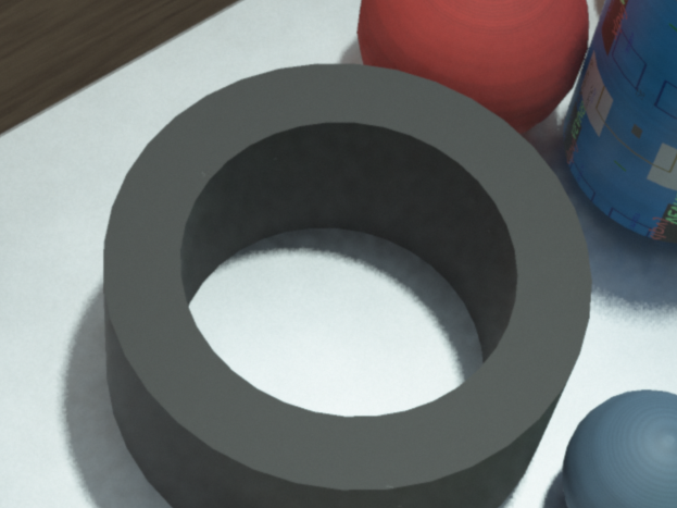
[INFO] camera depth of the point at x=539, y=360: 40.2 cm
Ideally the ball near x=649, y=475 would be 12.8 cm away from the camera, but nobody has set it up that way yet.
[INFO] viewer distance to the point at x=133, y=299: 40 cm
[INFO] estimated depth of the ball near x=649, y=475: 40.1 cm
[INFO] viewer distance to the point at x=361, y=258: 46.7 cm
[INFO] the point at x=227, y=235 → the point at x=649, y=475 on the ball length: 12.1 cm
